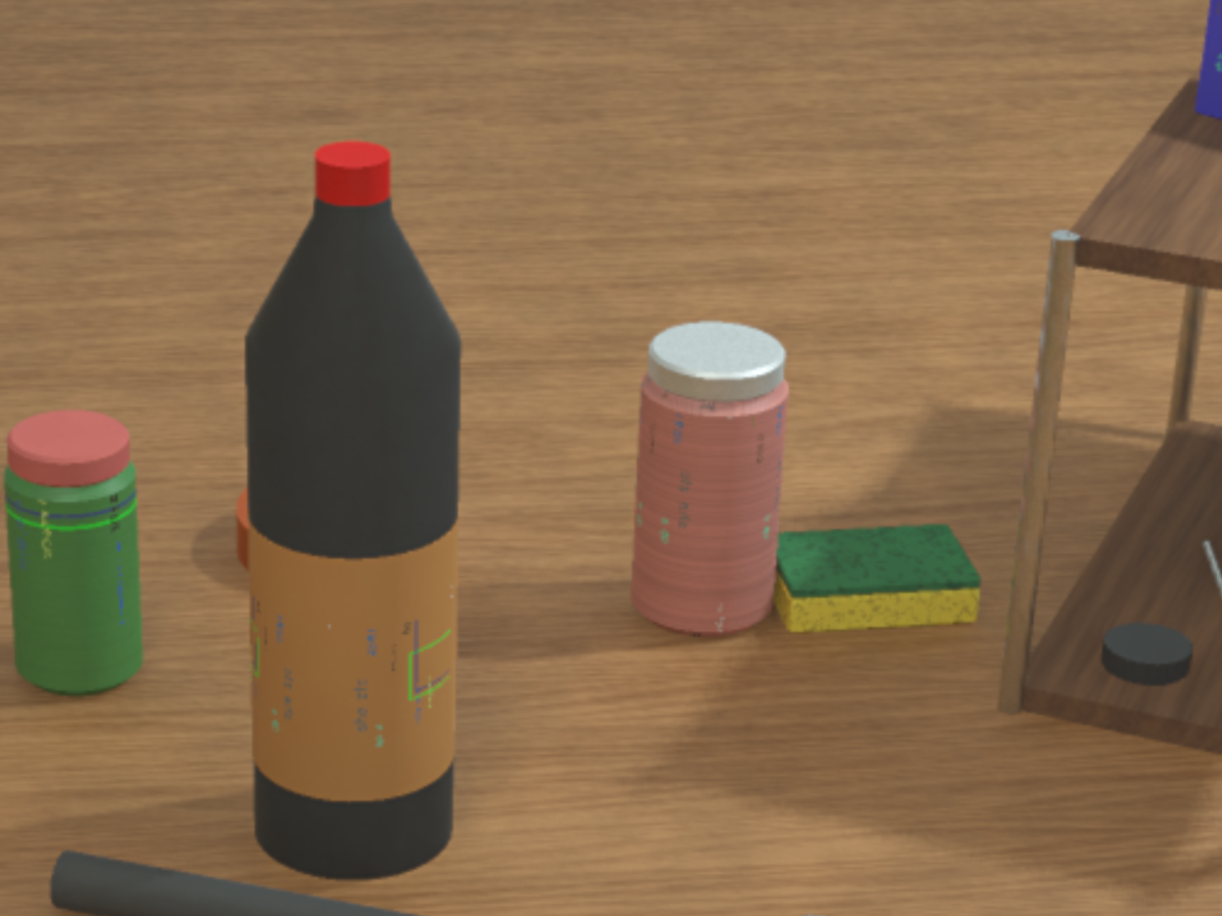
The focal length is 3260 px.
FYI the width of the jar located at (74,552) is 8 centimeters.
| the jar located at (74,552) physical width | 8 centimeters |
